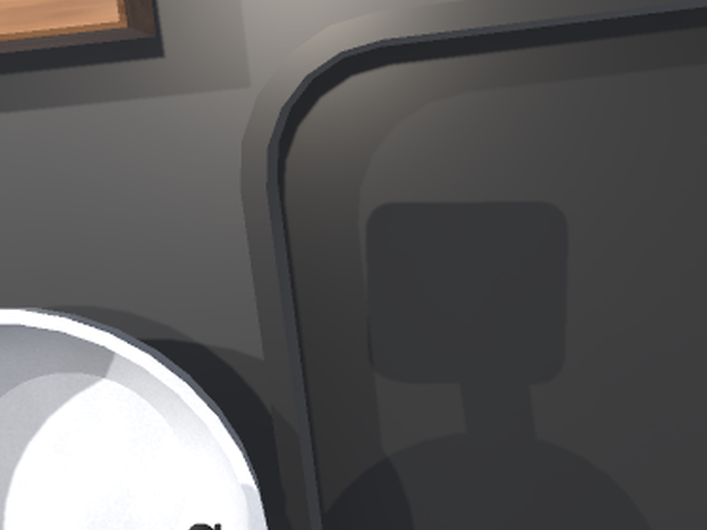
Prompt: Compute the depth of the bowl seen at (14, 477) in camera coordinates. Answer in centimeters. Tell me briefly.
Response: It's roughly 19.9 cm from the lens.

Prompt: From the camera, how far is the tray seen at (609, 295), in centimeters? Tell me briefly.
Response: Its depth is about 18.7 cm.

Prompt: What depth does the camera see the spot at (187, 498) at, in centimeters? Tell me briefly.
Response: Close to 19.9 cm.

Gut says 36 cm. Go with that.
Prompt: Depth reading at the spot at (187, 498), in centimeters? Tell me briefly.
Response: Around 19.9 cm.

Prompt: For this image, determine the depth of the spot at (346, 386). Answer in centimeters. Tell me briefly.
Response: The camera is 19.3 cm from the spot at (346, 386).

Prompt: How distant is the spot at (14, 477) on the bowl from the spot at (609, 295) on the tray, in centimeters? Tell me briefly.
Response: About 15.8 cm, straight-line.

